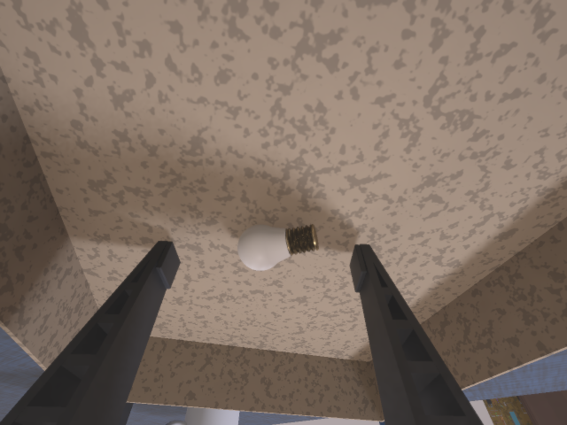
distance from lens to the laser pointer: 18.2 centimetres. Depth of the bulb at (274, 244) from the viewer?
11 centimetres

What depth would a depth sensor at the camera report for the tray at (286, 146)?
9.7 centimetres

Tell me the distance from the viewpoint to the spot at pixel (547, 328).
11.7 centimetres

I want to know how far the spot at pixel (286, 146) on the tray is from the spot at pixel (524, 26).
7.3 centimetres

